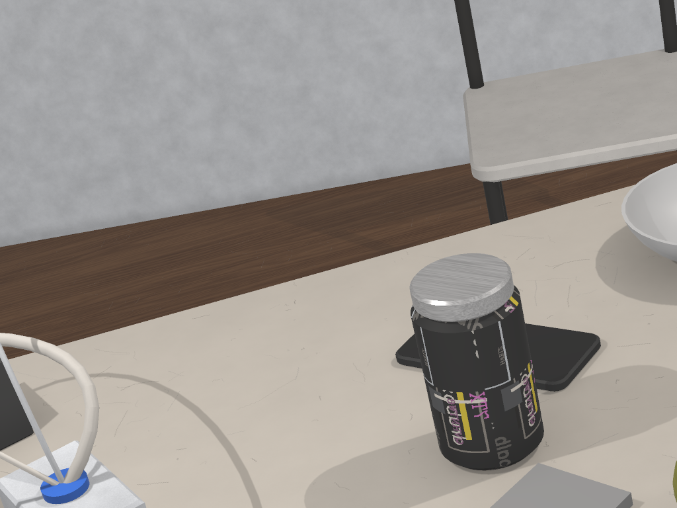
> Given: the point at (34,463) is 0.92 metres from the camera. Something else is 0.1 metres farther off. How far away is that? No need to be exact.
That comes to 1.02 metres.
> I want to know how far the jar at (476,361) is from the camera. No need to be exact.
1.02 metres from the camera.
